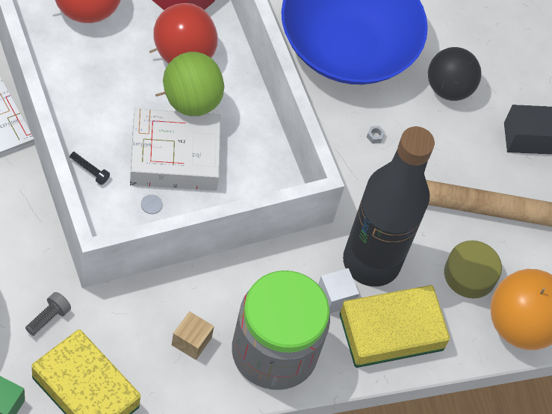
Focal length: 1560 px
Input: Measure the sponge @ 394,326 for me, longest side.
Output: approx. 0.1 m
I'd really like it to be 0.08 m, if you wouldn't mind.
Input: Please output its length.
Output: approx. 0.1 m
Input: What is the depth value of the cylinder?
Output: approx. 1.55 m
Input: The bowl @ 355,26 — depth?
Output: approx. 1.69 m
